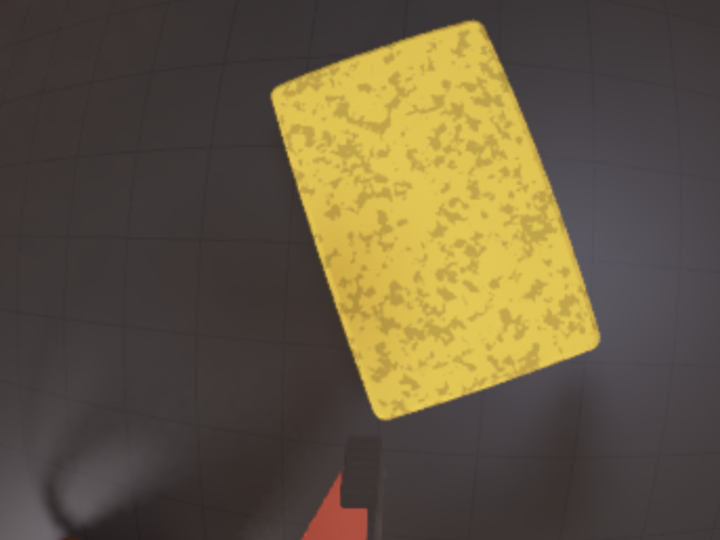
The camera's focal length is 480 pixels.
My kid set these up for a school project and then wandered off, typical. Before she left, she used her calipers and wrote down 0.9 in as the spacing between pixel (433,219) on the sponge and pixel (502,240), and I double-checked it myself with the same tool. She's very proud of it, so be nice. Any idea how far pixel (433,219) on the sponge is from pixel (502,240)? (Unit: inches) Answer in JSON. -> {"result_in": 0.9}
